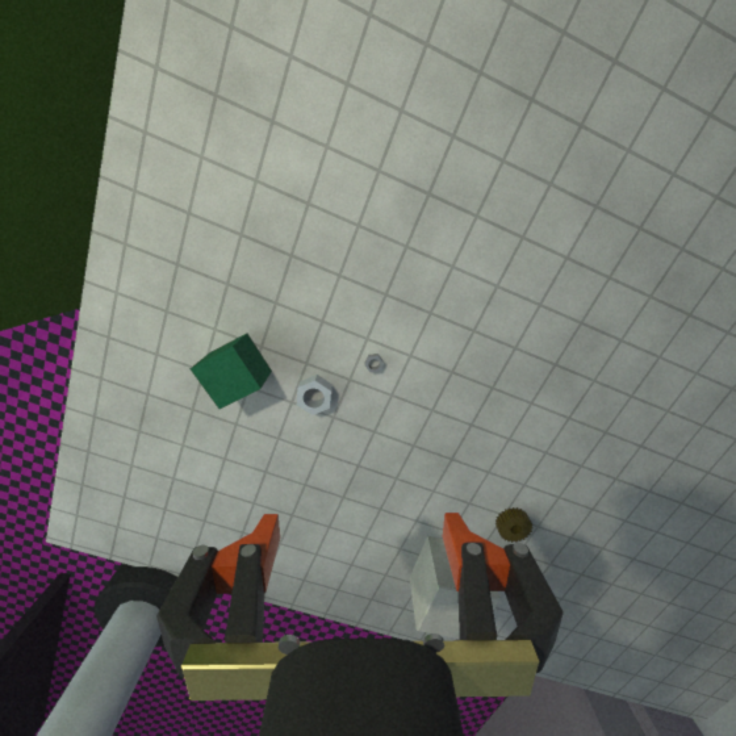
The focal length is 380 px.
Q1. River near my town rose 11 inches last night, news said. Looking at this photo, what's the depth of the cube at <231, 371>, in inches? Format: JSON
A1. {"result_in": 10}

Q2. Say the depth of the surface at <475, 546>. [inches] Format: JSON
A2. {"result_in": 5}

